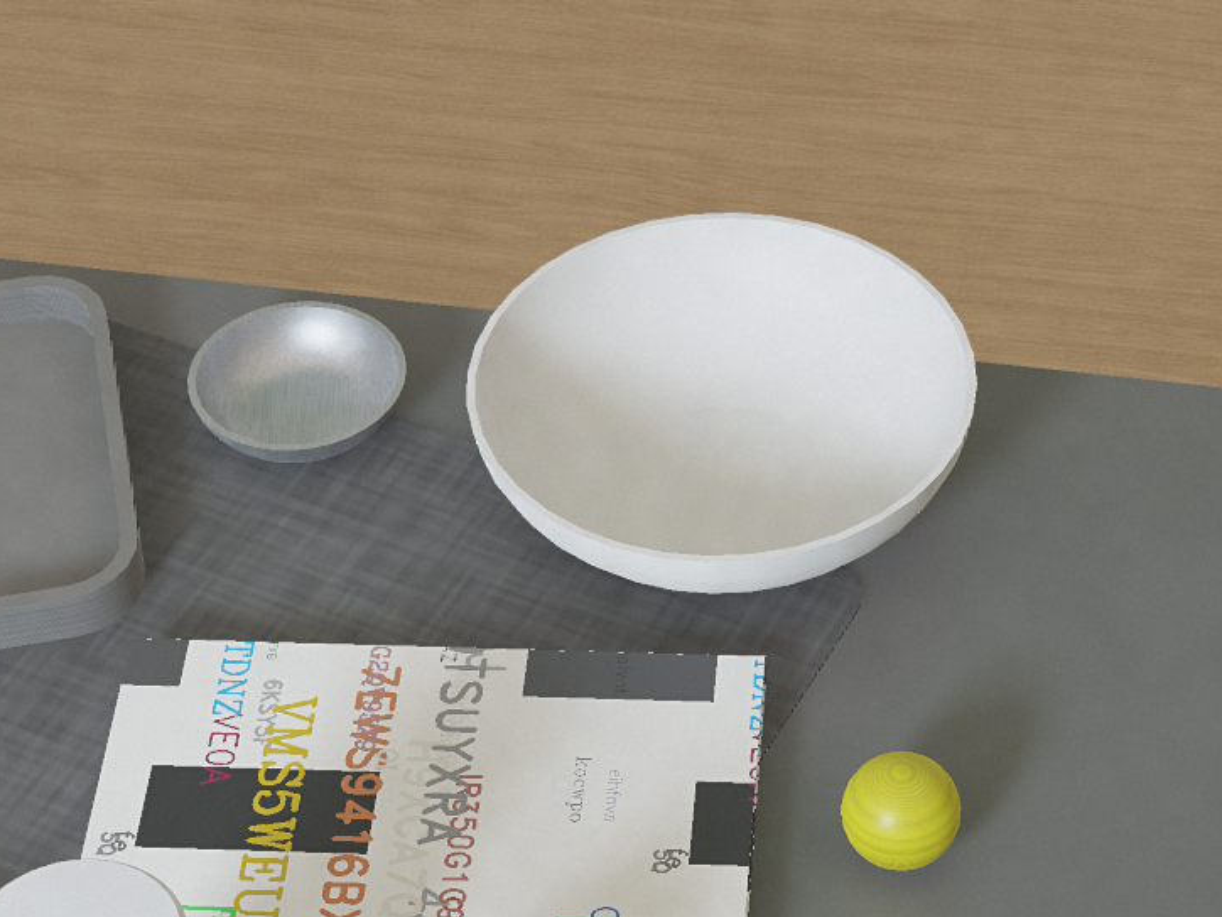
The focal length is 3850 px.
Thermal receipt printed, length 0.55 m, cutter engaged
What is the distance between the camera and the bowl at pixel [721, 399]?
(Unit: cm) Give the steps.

Real span ~ 18.2 cm
Edges: (468, 402), (973, 402)
Apparent span = 973 - 468 = 505 px
Depth = focal length * real span / apparent span = 3850 * 18.2 / 505 = 138.8 cm
